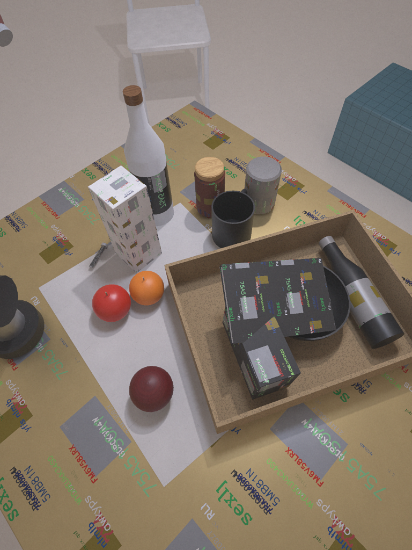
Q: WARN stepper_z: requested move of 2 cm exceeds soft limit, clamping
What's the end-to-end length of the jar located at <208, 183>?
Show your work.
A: Depth: about 78.3 cm
Opposite edges: (209, 157), (209, 216)
Apparent span = 216 - 157 = 59 px
Focal length: about 360 px
Actual span = depth * apparent span / focal length = 78.3 * 59 / 360 = 12.8 cm
